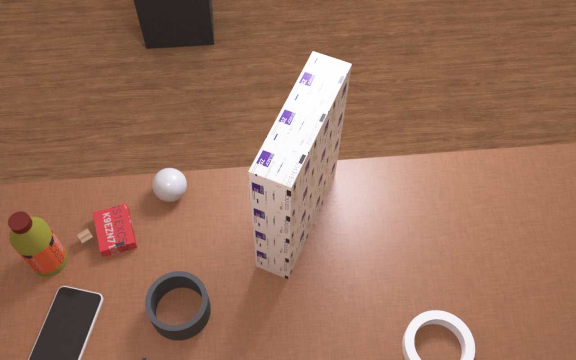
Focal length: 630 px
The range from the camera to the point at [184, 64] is 2.368 meters.
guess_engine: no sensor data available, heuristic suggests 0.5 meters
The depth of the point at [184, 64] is 2.368 meters.
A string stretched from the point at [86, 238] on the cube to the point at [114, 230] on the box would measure 0.046 meters.
